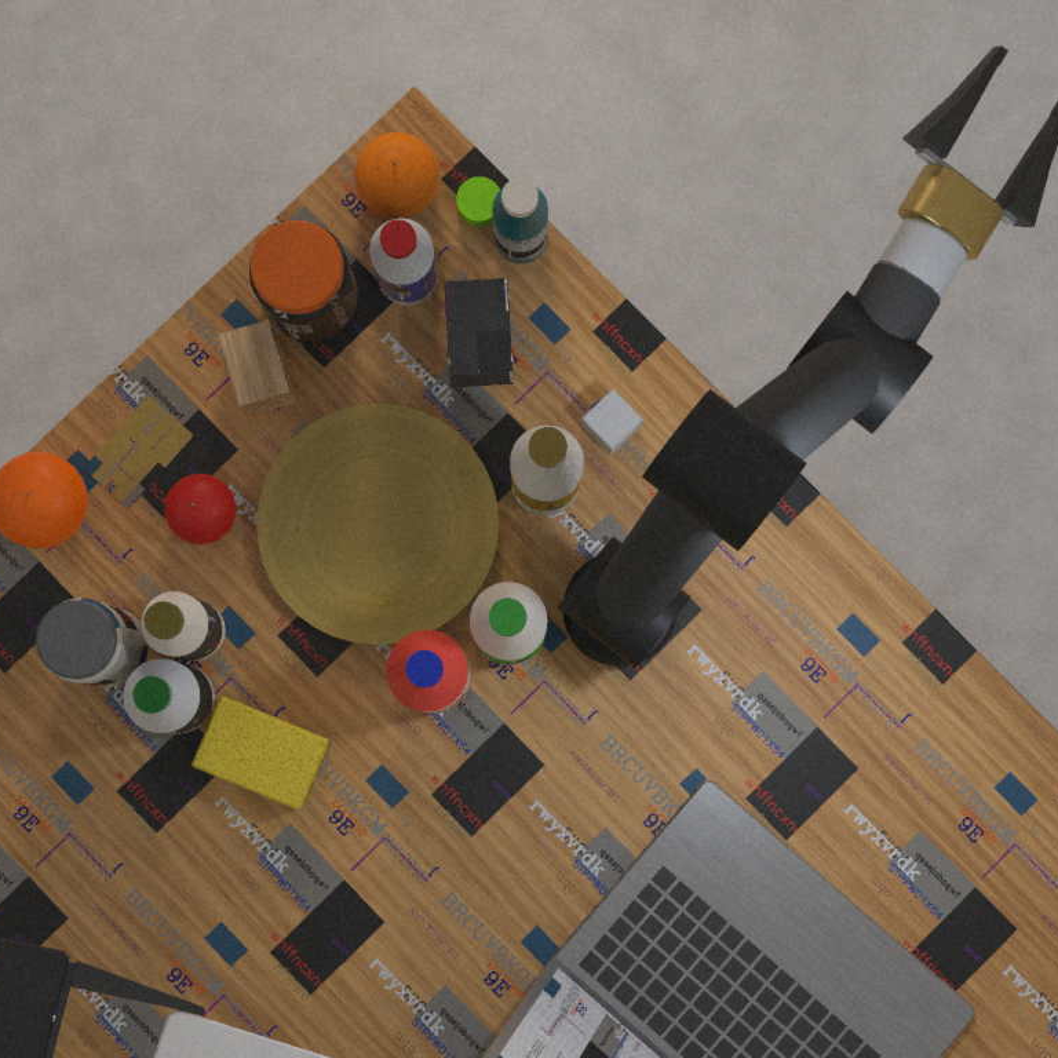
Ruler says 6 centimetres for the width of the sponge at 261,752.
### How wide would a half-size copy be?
3 centimetres

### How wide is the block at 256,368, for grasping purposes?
around 4 centimetres

